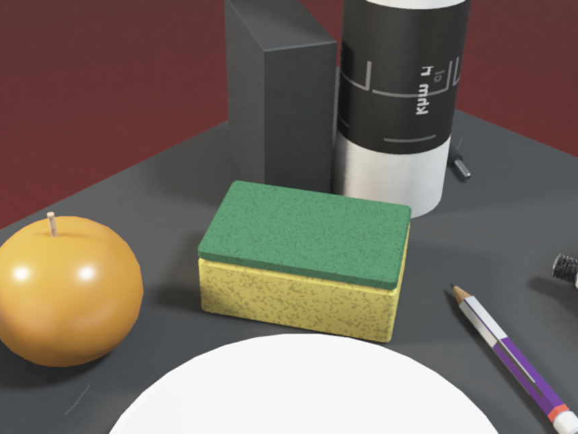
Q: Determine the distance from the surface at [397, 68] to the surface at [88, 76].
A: About 75.4 inches
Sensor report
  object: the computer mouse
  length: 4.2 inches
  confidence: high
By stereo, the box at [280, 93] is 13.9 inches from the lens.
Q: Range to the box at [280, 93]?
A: 13.9 inches
